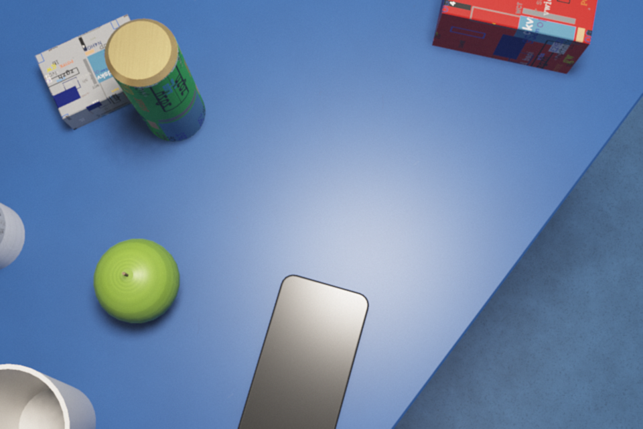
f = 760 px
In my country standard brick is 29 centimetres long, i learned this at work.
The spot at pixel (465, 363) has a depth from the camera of 135 centimetres.
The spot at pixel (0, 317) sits 64 centimetres from the camera.
